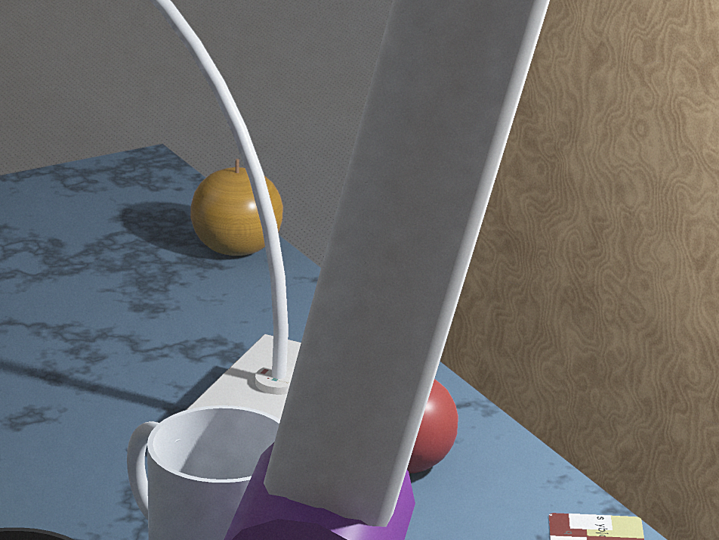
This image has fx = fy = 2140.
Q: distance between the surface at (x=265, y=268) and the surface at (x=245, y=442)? 14.6 inches
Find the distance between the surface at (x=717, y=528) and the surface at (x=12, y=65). 111.9 inches
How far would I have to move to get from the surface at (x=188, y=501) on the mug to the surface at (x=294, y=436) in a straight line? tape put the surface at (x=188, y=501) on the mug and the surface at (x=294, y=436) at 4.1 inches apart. 4.1 inches
